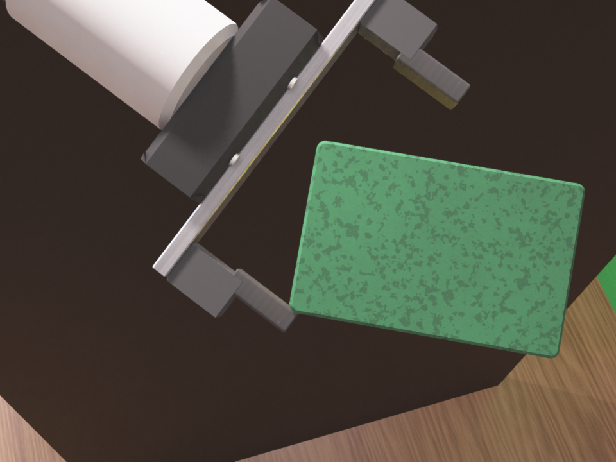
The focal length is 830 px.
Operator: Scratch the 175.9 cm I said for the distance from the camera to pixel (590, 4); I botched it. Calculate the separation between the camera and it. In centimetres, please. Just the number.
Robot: 50.4
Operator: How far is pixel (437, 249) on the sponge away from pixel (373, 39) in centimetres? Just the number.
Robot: 8
